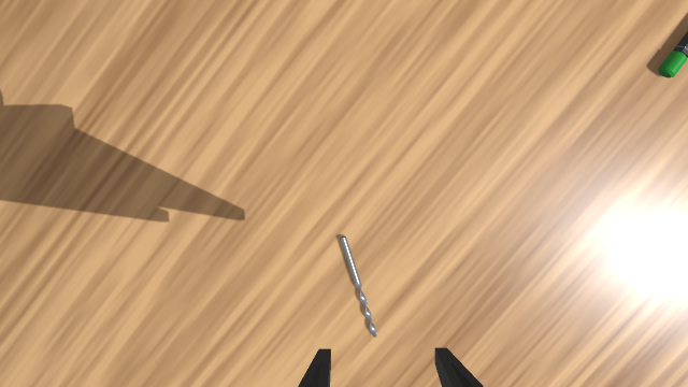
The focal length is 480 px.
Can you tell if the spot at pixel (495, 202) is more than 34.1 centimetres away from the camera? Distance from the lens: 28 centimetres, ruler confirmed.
No
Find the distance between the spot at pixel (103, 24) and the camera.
26.1 centimetres
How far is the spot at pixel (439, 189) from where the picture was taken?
27.8 centimetres
